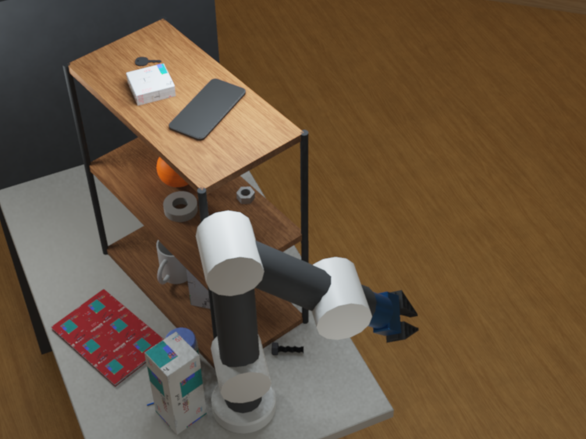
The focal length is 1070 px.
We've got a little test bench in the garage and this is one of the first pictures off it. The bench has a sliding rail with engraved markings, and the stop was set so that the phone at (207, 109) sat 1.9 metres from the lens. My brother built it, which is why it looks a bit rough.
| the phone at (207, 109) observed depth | 1.9 metres |
